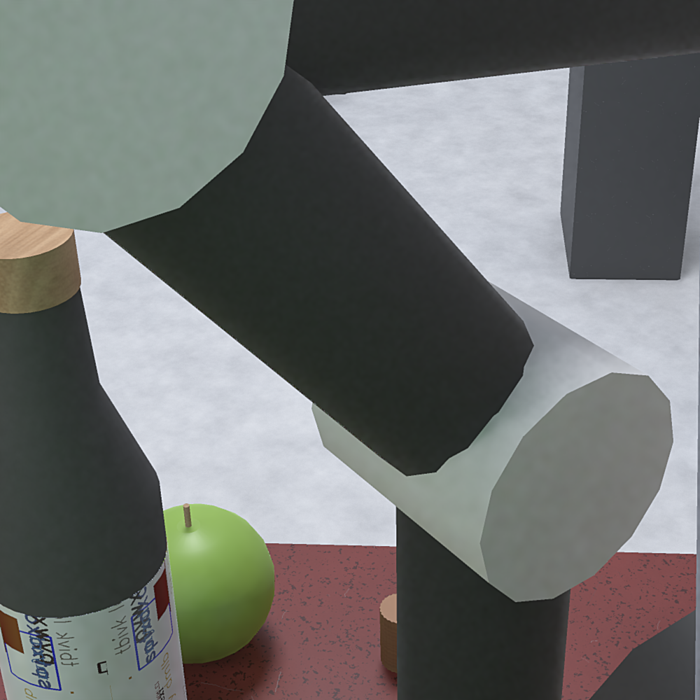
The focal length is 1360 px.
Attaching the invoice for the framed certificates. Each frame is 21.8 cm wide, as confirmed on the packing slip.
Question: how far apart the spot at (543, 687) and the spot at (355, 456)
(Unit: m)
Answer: Around 0.093 m.

